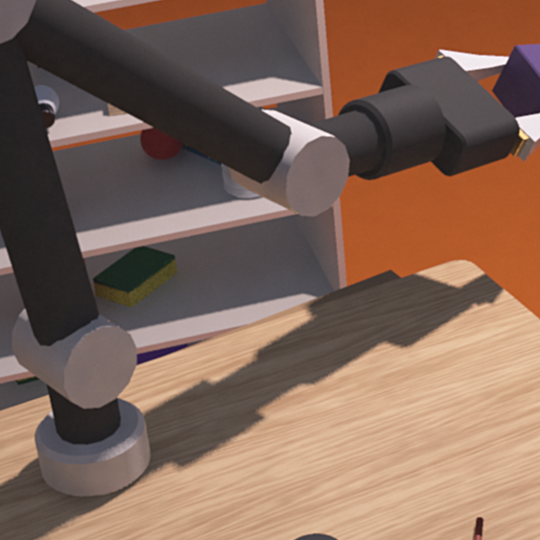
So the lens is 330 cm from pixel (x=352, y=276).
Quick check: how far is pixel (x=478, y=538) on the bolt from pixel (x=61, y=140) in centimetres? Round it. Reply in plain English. Straight line: 129 cm.
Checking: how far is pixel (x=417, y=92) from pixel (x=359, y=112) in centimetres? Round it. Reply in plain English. It comes to 6 cm.
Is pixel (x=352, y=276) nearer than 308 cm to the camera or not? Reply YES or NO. NO
